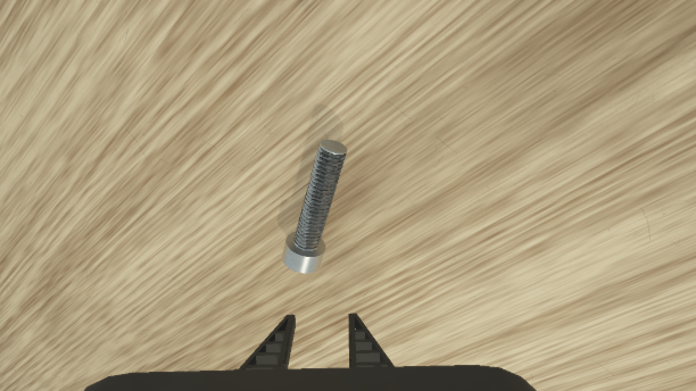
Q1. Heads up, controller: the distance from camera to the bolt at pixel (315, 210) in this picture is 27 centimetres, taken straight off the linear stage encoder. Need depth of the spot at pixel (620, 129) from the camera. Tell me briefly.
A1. 22.9 centimetres from the camera.

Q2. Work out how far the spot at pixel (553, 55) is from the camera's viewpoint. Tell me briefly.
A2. Depth: 22.1 centimetres.

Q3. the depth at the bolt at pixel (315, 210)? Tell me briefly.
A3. Depth: 27 centimetres.

